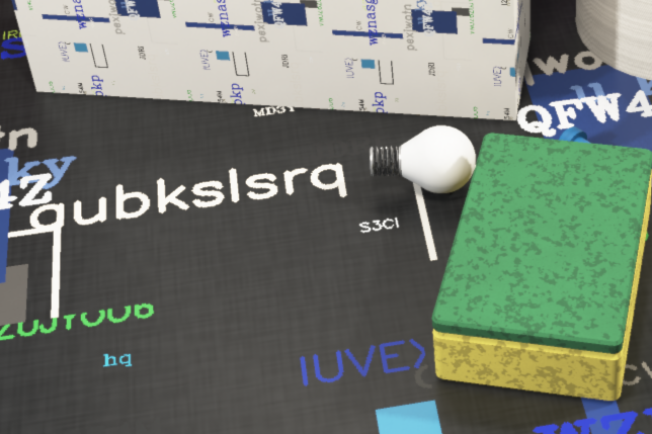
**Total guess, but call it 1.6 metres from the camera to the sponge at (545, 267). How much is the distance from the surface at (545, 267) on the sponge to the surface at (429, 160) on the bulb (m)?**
0.08 metres

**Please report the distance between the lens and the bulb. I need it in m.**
0.59 metres

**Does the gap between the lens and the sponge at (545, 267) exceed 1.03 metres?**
no

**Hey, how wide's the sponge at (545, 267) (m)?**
0.06 metres

